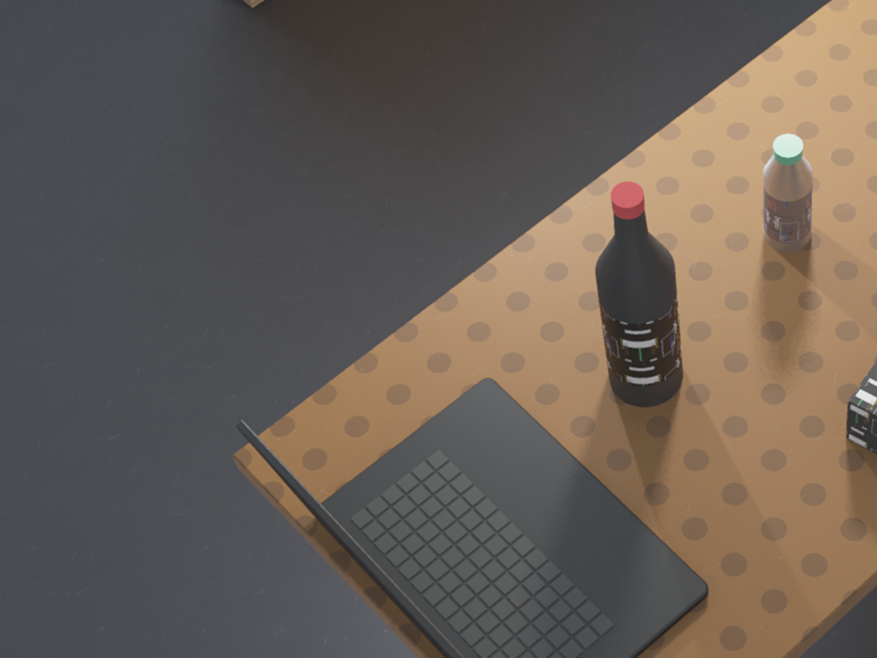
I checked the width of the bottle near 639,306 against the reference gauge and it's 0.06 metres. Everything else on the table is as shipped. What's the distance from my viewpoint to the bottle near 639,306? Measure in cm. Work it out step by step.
Real span = 6.0 cm (given)
Edges: (598, 297), (676, 291)
Span in the image = sqrt((676 - 598)^2 + (297 - 291)^2) = 78 px
Focal length: about 1950 px
Distance from the camera = focal length * real span / span in the image = 1950 * 6.0 / 78 = 150.0 cm
